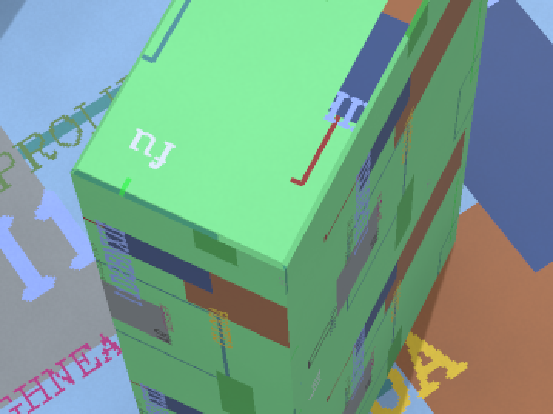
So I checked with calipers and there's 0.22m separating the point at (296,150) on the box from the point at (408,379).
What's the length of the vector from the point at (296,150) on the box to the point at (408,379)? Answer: 0.22m
